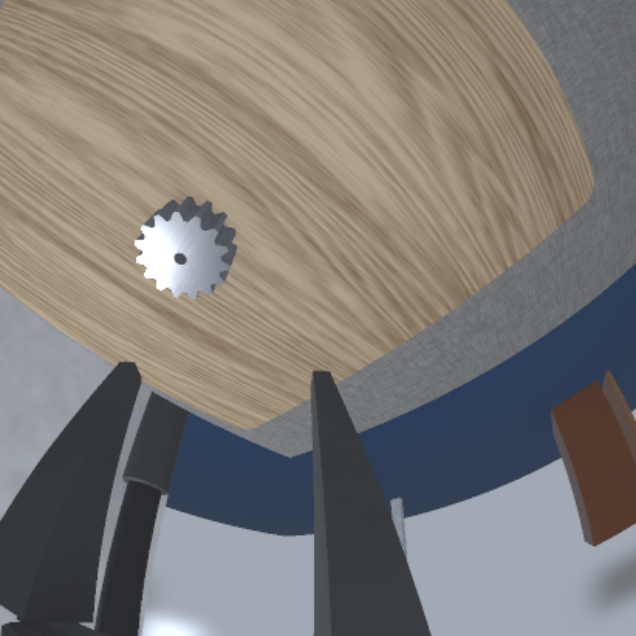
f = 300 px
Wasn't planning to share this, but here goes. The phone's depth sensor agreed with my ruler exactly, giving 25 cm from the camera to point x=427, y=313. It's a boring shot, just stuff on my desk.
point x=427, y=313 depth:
25 cm
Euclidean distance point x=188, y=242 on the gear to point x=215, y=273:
3 cm
